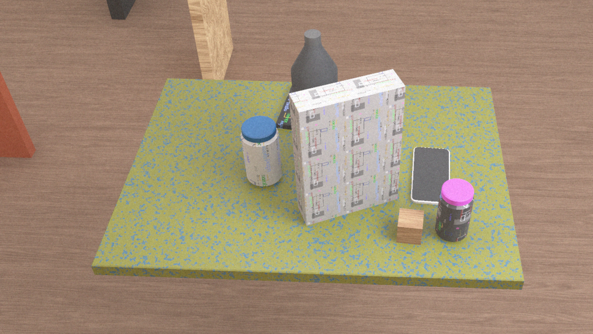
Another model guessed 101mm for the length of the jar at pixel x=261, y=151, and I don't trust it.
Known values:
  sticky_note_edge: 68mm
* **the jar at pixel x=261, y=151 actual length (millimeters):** 143
